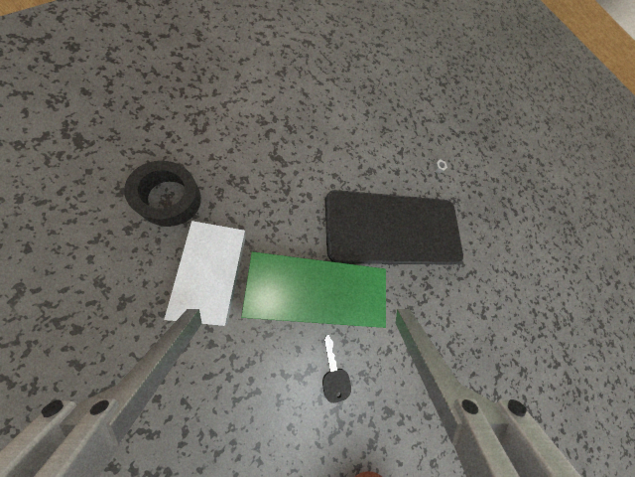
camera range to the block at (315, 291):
17.6 cm.
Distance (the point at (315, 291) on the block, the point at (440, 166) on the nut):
22.6 cm.
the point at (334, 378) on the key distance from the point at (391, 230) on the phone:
14.3 cm.
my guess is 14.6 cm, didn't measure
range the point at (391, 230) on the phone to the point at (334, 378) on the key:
14.3 cm.
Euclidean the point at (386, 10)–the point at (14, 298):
50.3 cm.
